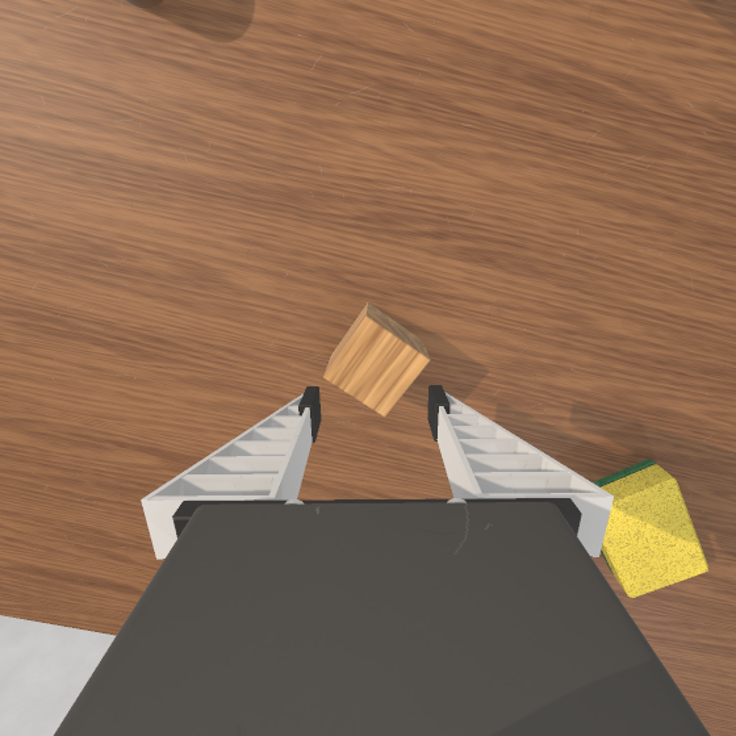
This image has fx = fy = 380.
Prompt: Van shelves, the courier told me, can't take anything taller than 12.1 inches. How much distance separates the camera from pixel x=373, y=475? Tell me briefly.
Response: The distance from the camera to pixel x=373, y=475 is 11.1 inches.

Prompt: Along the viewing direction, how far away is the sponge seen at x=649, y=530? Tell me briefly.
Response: The z-distance from the camera to the sponge seen at x=649, y=530 is 10.3 inches.

